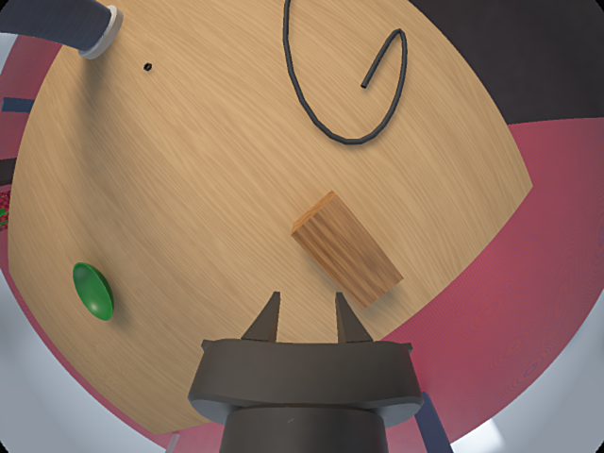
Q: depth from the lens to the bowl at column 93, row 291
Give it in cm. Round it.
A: 26cm.
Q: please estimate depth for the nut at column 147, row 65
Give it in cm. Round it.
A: 18cm.
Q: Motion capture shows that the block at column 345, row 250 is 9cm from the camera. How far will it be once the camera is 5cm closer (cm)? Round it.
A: 4cm.
